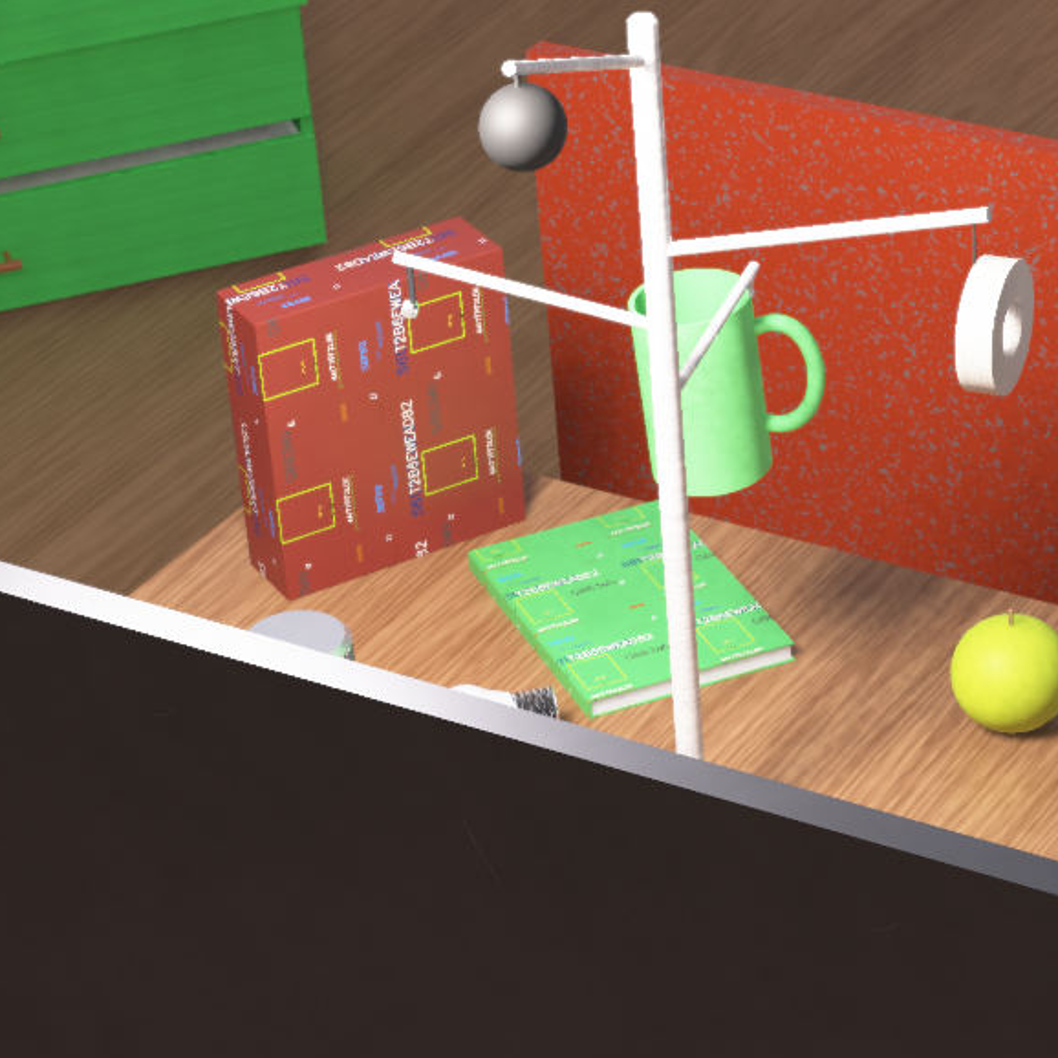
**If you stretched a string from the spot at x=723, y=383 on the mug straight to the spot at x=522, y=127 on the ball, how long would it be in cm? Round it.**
About 39 cm.

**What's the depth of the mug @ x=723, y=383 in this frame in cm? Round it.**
About 232 cm.

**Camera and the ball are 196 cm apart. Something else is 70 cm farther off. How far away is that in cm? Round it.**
266 cm.

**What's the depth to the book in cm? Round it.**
About 258 cm.

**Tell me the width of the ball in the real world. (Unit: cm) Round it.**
About 4 cm.

